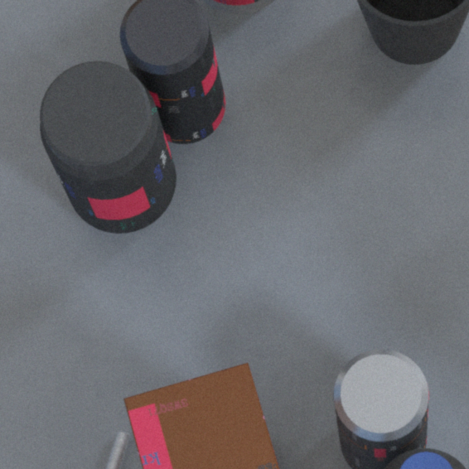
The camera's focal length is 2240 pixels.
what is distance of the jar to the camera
1.3 meters.

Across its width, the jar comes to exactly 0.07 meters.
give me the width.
0.07 meters.

